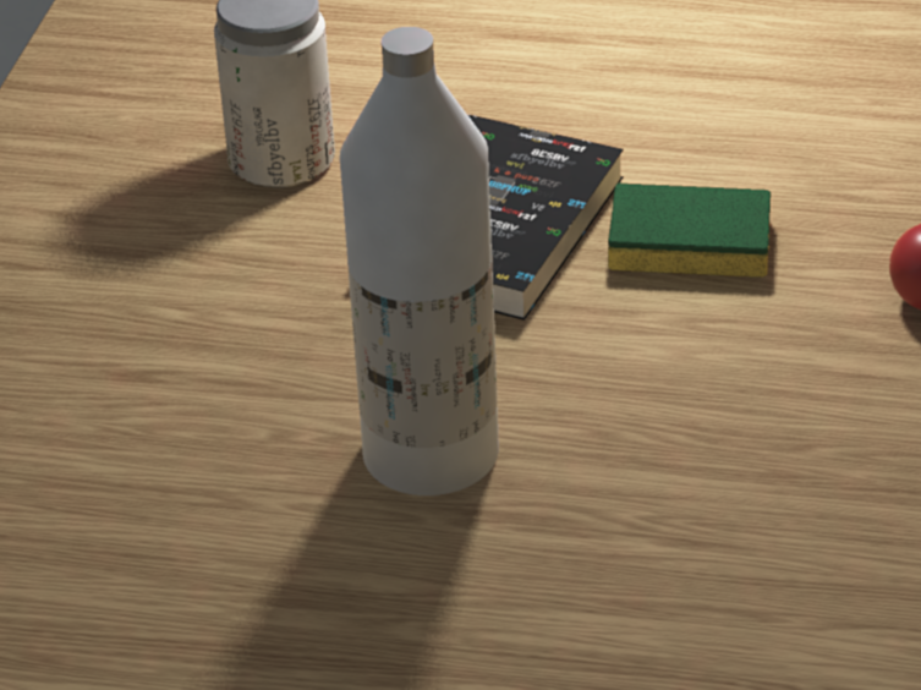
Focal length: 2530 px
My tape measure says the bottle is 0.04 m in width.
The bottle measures 0.04 m across.
